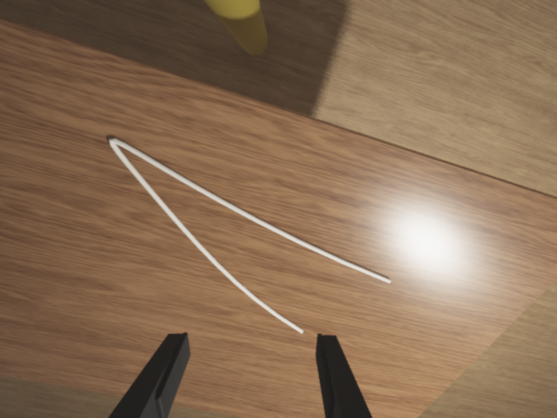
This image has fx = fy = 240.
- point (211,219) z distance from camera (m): 0.36
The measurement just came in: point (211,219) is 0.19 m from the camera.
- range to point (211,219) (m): 0.19
